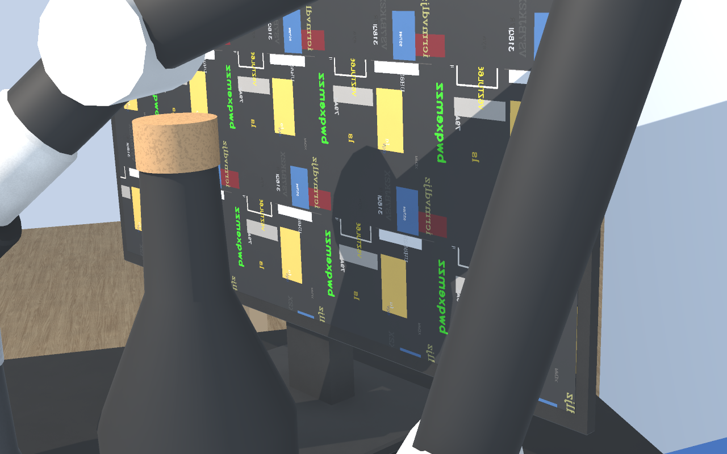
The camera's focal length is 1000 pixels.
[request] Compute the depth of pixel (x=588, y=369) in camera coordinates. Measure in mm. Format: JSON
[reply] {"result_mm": 595}
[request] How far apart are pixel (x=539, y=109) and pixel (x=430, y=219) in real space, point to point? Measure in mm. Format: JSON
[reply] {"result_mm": 251}
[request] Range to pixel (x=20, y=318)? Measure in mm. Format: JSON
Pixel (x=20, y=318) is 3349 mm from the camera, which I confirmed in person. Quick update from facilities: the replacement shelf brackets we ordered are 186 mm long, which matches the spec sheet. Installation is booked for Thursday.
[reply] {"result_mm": 3349}
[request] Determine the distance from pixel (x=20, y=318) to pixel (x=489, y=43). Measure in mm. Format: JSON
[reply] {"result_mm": 3033}
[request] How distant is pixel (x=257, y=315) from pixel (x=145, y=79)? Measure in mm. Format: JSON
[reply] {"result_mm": 1382}
